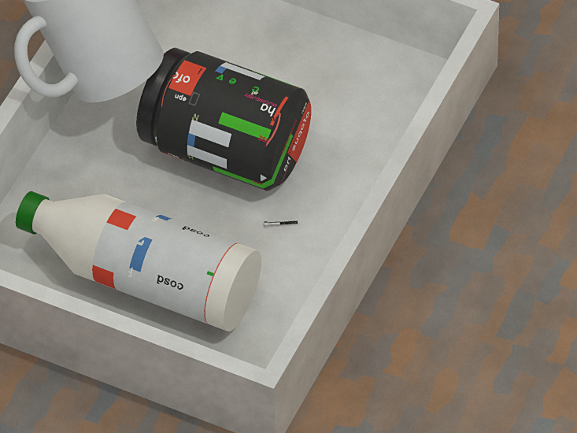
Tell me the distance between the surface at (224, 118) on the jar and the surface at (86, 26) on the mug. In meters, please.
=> about 0.12 m
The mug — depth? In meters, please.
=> about 3.16 m
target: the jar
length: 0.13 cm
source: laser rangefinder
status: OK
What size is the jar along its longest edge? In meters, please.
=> I think there's been a mix-up: it looks like 0.13 m, not 0.13 cm.
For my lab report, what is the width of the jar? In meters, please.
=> about 0.08 m
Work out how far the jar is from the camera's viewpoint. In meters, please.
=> about 3.19 m
